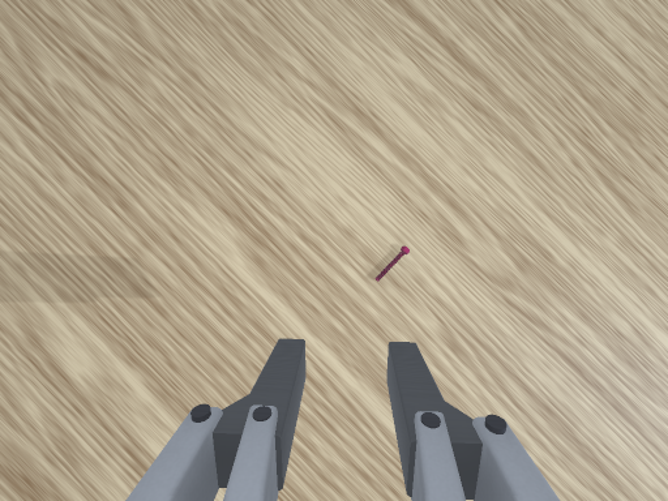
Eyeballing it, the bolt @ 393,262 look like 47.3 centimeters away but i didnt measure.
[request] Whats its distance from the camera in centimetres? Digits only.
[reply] 19
